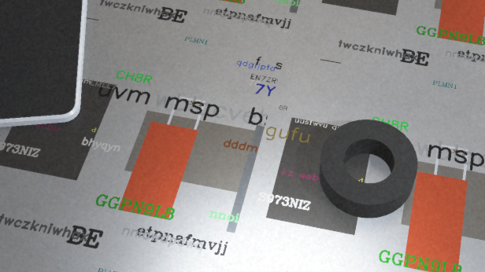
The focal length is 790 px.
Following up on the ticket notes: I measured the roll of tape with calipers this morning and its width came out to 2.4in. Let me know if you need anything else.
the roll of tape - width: 2.4in.
